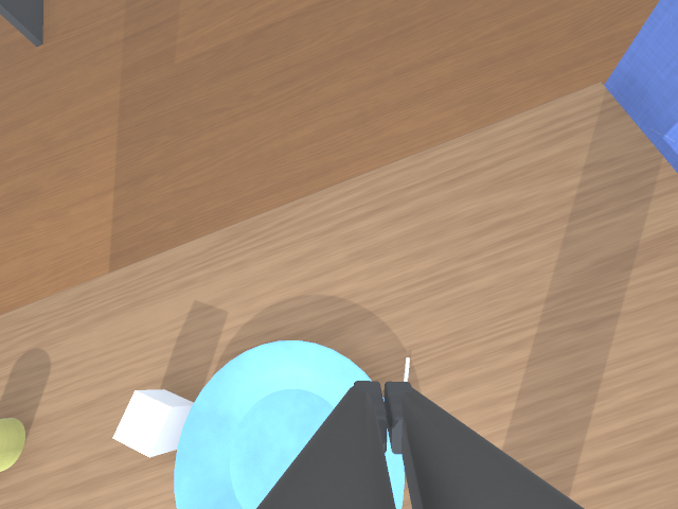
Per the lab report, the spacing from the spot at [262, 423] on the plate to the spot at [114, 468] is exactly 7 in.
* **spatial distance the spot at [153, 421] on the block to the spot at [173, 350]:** 3.5 in.
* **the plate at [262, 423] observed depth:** 14.8 in.
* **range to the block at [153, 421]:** 13.9 in.
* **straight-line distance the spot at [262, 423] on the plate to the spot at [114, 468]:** 7 in.
